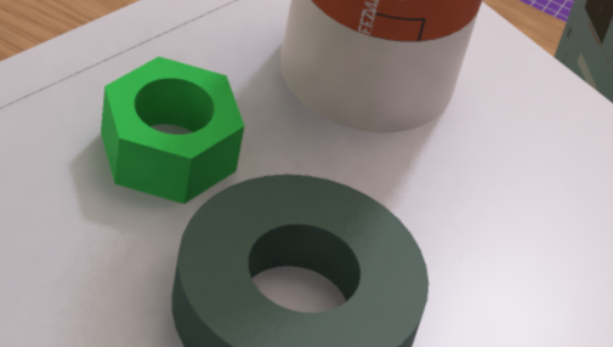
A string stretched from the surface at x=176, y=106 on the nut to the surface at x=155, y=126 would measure 10 mm.
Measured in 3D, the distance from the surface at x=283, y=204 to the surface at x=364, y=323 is 47 mm.
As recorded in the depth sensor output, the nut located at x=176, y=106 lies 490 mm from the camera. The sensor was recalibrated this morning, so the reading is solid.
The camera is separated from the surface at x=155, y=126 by 495 mm.
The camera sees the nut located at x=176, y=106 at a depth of 490 mm.
